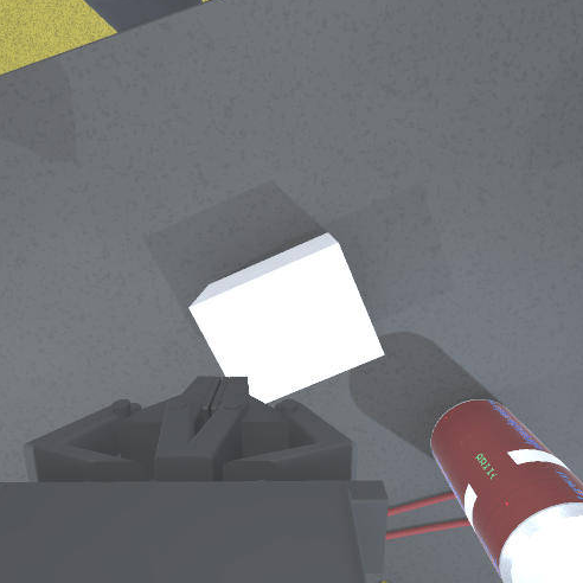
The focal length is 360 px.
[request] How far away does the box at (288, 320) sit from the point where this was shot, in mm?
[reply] Around 217 mm.
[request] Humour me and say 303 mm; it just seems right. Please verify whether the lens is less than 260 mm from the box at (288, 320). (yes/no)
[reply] yes
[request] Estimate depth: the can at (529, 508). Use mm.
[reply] Somewhere near 201 mm.
